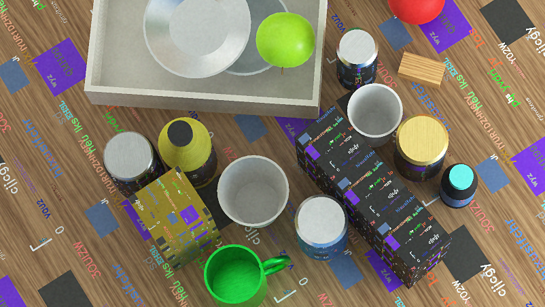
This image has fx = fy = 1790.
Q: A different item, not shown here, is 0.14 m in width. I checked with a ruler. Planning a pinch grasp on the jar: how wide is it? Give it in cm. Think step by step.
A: Distance ≈ 219.7 cm
Edges: (108, 175), (153, 145)
Span in pixels = sqrt((153 - 108)^2 + (175 - 145)^2) = 54 px
Physical span = distance * span in pixels / focal length = 219.7 * 54 / 1790 = 6.6 cm
